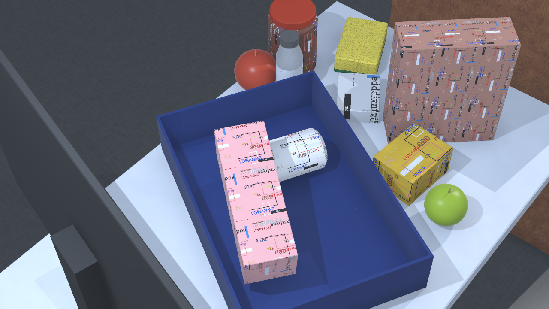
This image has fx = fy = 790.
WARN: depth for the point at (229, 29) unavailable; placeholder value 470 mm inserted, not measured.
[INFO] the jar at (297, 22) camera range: 1251 mm
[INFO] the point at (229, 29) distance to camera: 2422 mm
